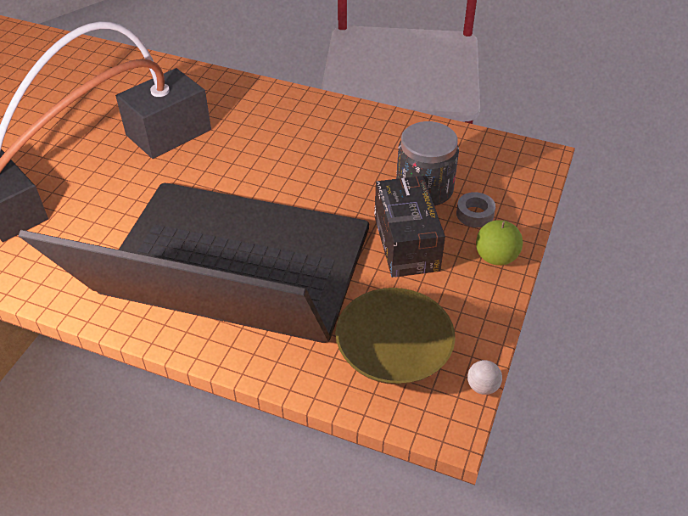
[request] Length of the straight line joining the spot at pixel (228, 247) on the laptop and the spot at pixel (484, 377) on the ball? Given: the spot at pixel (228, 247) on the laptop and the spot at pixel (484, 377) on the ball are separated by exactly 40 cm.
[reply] 40 cm
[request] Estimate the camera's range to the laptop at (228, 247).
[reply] 108.2 cm
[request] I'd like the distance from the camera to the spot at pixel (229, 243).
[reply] 108.8 cm
